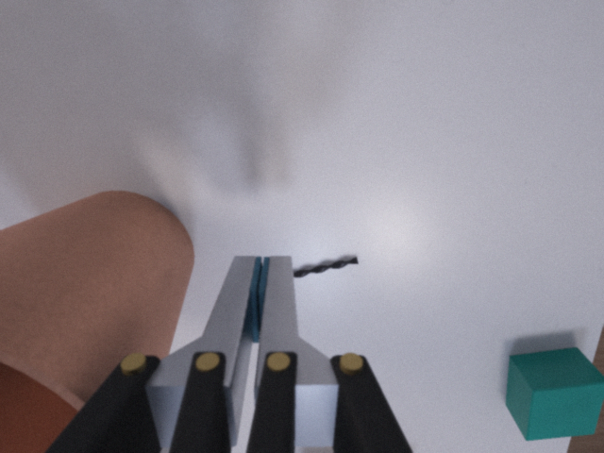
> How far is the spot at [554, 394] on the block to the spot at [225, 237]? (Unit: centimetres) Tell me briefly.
Roughly 18 cm in a straight line.
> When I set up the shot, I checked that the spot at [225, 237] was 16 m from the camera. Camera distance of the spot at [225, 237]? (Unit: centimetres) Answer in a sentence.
It looks closer to 16.1 cm, so I'd double-check that 16 m.
